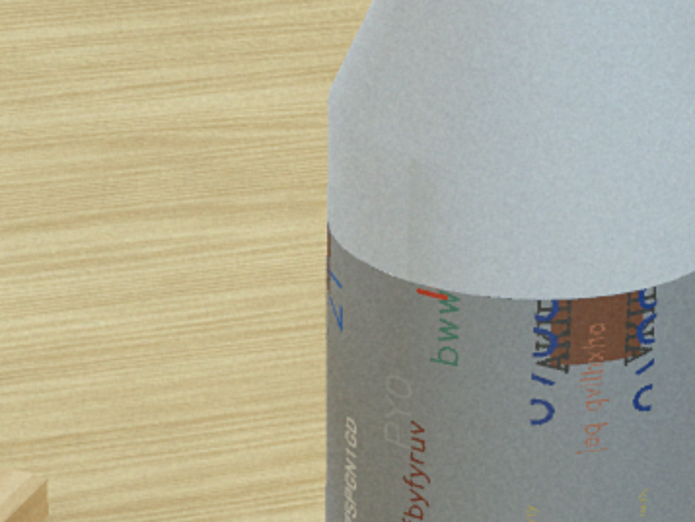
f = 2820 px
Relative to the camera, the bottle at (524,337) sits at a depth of 16 inches.
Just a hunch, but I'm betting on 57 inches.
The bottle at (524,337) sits 16 inches from the camera.
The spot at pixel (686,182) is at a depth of 16 inches.
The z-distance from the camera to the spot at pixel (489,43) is 15 inches.
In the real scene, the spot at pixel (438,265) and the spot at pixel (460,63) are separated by 1 inch, point to point.
